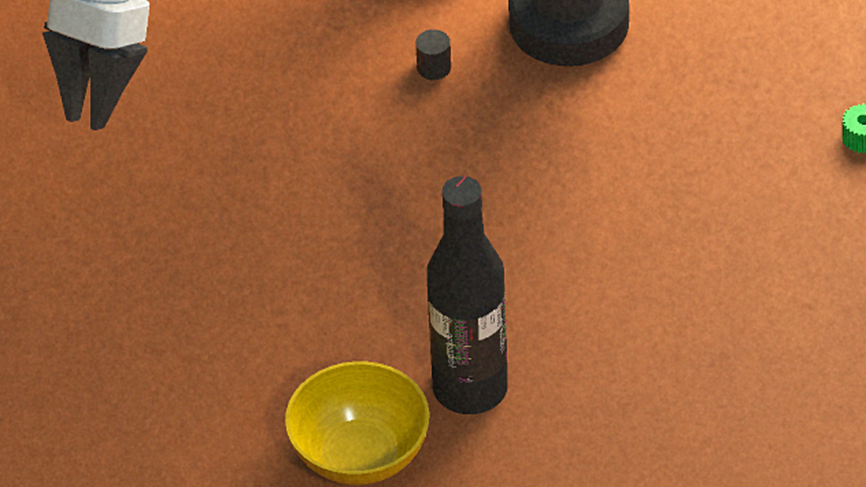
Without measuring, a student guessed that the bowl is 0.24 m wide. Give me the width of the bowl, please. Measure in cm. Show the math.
Distance ≈ 375.7 cm
Opposite edges: (285, 422), (428, 422)
Apparent span = 428 − 285 = 143 px
Focal length ≈ 4820 px
Real span = distance × apparent span ÷ focal length = 375.7 × 143 ÷ 4820 = 11.1 cm
